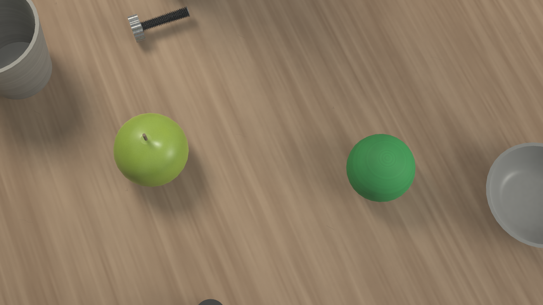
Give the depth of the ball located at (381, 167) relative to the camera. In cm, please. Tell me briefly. It's about 49.5 cm away.
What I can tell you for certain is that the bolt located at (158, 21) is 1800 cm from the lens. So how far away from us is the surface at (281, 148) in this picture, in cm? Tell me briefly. 55.4 cm or so.
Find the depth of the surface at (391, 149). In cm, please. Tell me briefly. 49.9 cm from the camera.
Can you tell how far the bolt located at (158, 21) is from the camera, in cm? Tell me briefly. About 57.1 cm, going by the photo. Is 1800 cm a typo?
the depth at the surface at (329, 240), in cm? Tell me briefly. Depth: 53.1 cm.
